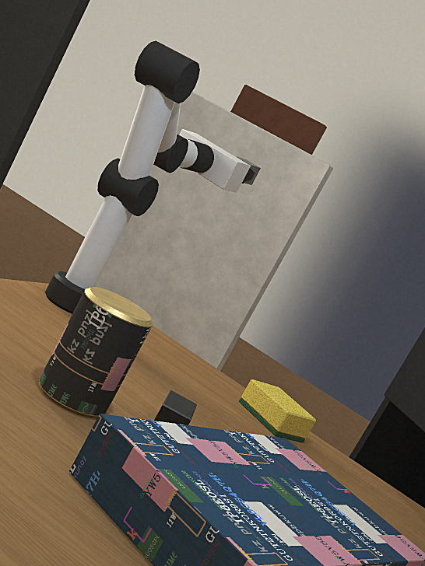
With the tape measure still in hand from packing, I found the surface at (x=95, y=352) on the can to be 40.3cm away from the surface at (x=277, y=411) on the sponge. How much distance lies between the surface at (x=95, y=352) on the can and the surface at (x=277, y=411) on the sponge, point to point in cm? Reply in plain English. It comes to 40.3cm.
